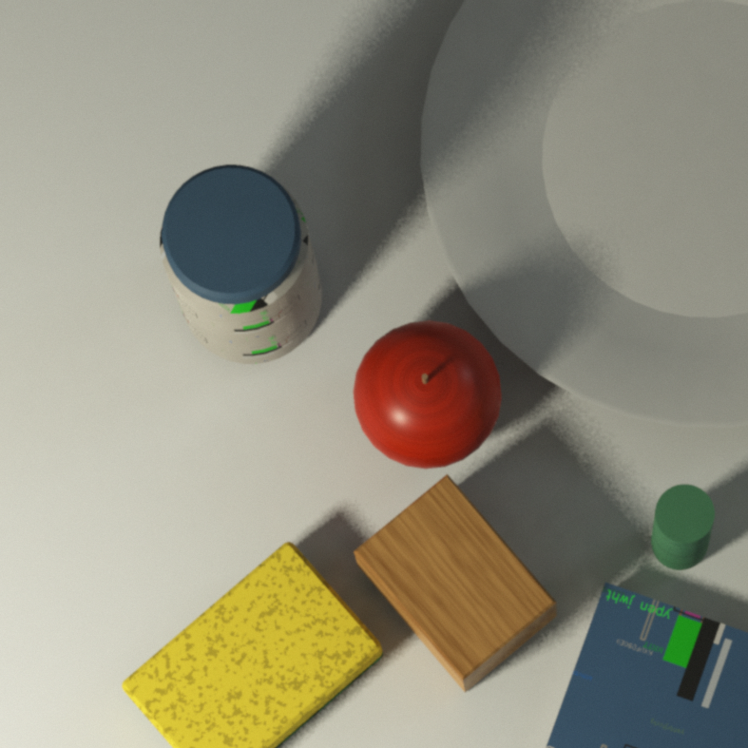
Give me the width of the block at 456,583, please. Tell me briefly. It's about 6 cm across.
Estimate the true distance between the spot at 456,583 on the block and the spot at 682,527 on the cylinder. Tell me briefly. Approximately 10 cm.
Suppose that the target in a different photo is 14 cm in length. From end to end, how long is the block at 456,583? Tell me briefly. My estimate is 8 cm.
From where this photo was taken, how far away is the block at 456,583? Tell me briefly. It's roughly 184 cm from the lens.
